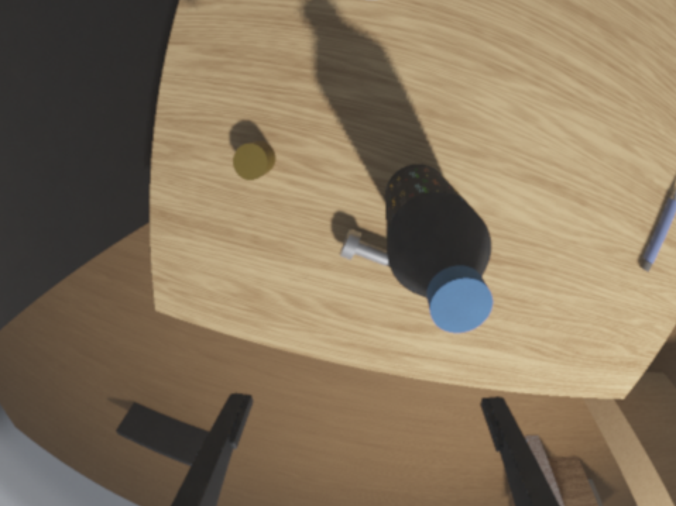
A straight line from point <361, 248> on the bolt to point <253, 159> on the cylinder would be 0.14 m long.
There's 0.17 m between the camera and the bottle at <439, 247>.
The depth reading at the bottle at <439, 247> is 0.17 m.
